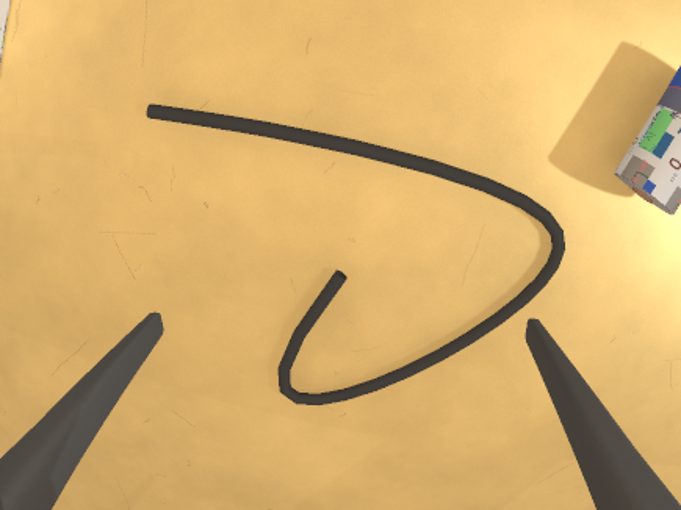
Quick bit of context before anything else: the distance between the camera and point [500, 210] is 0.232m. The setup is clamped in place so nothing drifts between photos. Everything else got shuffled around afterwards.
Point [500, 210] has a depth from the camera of 0.232m.
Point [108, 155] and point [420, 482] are 0.278m apart.
